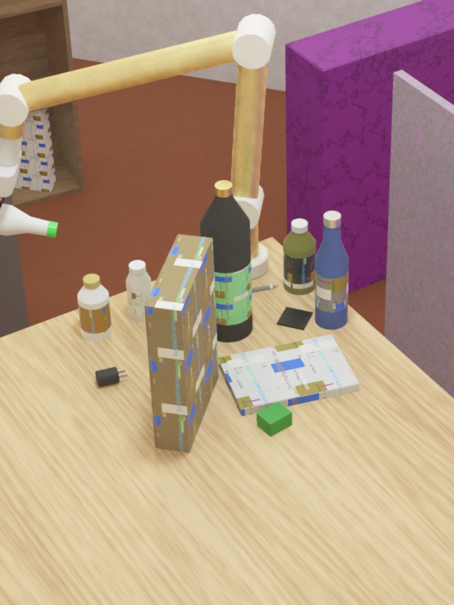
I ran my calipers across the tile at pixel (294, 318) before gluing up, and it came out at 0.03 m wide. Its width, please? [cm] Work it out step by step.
Physical span = 3.0 cm (as stated)
Answer: 3.0 cm
